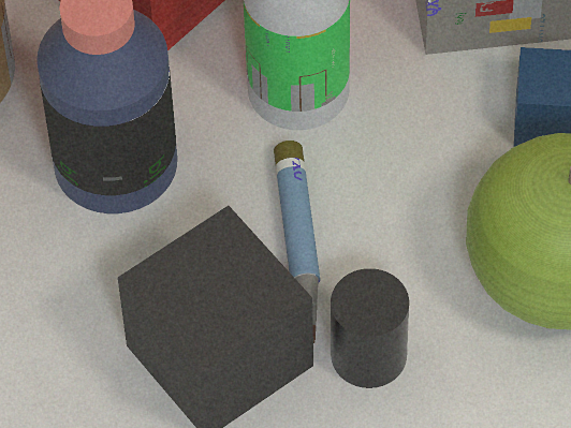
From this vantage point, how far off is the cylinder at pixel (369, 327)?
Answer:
About 43.5 in.
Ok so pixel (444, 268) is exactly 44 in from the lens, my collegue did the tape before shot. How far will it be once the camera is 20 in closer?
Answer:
That would be 24 in.
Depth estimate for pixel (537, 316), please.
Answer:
It's 42 in away.
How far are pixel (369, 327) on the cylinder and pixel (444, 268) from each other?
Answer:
Straight line: 2.9 in.
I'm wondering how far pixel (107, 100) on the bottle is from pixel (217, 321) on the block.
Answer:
3.9 in
